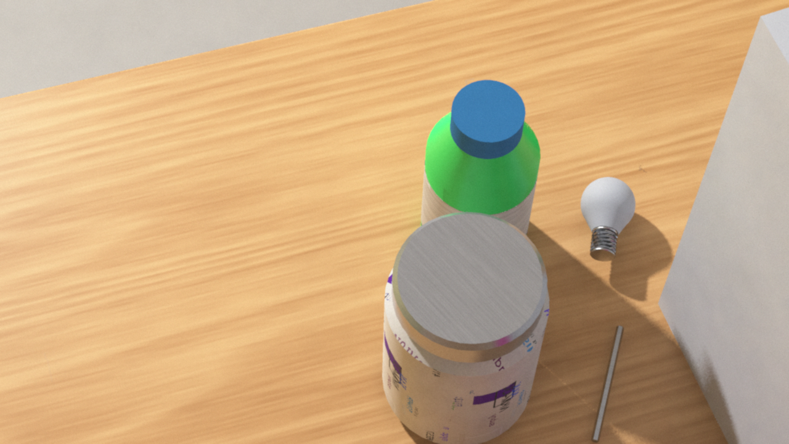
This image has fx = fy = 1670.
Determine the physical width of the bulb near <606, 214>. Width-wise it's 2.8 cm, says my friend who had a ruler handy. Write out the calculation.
True size ≈ 2.8 cm (as stated)
So the width is 2.8 cm.
